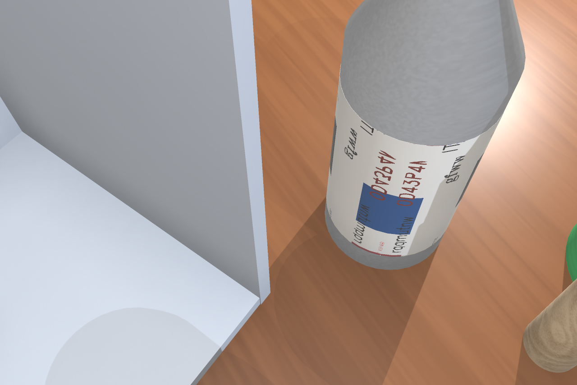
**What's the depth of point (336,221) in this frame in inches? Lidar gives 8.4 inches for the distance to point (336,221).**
8.4

